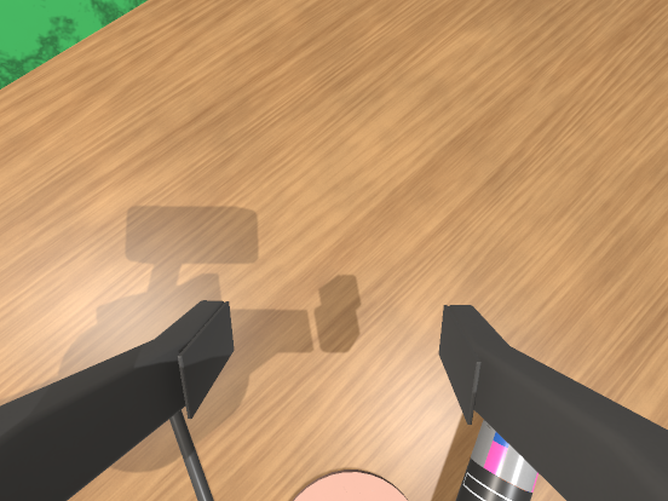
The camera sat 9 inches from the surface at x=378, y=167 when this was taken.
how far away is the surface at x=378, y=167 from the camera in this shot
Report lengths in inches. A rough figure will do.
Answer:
Measured from the camera, the surface at x=378, y=167 is 9 inches away.
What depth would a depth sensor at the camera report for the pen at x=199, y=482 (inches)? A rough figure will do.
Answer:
The camera is separated from the pen at x=199, y=482 by 7 inches.
